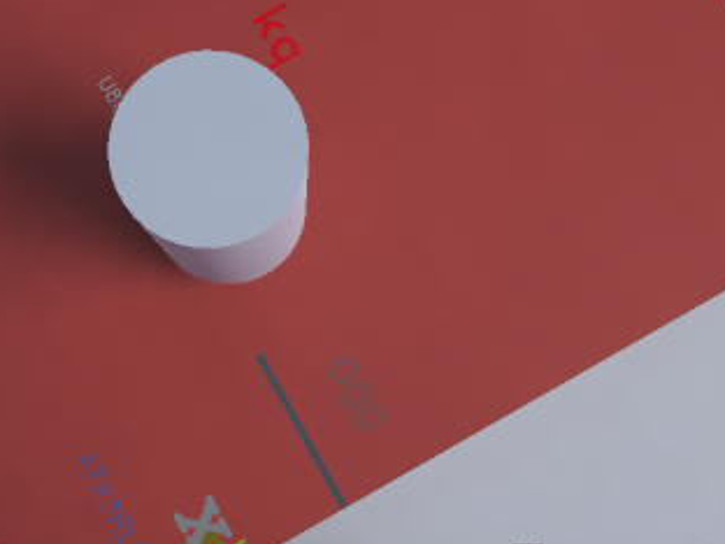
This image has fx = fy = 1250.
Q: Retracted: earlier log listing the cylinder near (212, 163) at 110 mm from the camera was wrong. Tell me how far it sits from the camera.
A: roughly 180 mm
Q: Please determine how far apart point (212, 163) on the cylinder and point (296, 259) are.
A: roughly 60 mm
